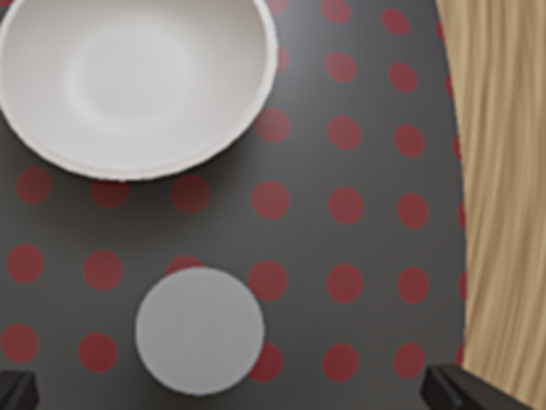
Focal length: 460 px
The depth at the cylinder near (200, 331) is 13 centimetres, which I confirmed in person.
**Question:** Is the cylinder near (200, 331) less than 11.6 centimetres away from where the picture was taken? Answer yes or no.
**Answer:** no

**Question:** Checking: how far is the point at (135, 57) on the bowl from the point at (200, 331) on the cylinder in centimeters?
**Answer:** approximately 13.7 centimetres

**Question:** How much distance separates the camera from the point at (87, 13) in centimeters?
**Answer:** approximately 19.7 centimetres

